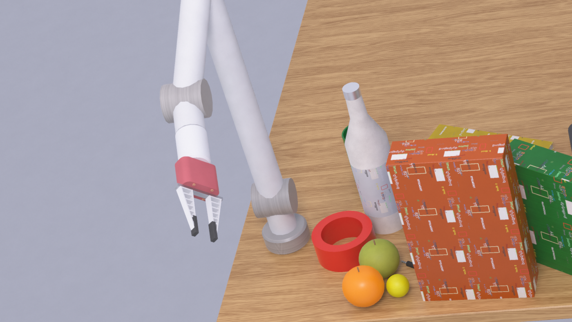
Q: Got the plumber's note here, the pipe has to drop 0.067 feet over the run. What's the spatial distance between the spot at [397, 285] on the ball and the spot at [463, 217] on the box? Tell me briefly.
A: Straight line: 0.7 feet.
